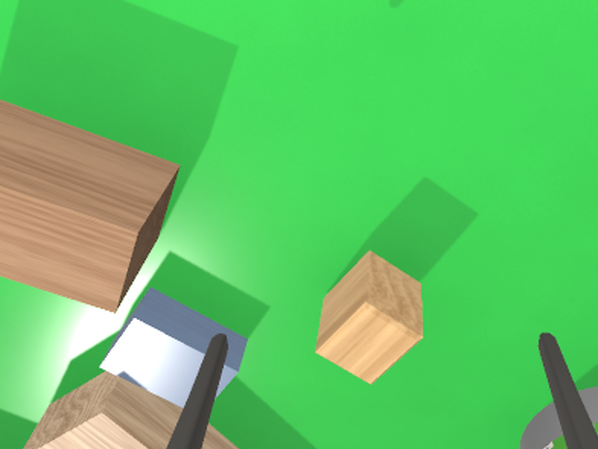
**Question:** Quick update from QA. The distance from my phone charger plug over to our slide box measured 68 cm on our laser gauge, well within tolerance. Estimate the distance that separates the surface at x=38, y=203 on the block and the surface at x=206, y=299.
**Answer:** 7.6 cm

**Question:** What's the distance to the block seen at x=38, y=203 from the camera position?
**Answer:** 17.2 cm

